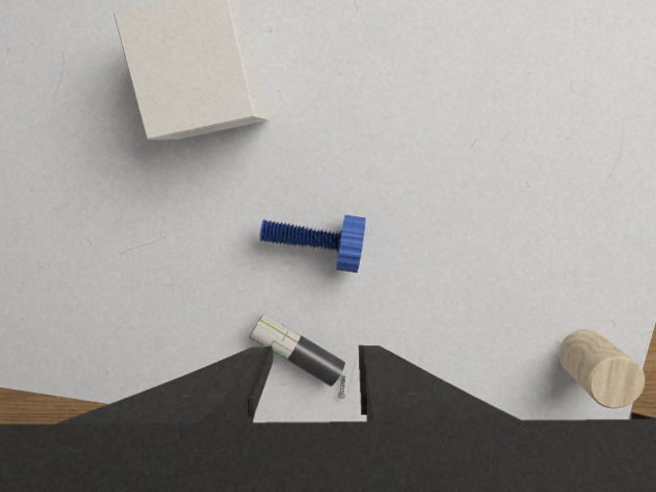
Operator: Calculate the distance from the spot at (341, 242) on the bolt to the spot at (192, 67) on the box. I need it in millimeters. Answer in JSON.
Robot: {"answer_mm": 138}
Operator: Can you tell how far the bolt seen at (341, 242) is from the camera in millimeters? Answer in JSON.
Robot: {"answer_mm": 353}
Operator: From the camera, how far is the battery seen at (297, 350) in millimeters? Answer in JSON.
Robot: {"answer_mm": 387}
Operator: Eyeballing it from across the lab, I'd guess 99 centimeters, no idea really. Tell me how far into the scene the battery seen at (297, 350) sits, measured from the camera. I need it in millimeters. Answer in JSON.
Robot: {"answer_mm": 387}
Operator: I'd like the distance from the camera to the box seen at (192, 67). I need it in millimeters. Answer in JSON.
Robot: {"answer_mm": 315}
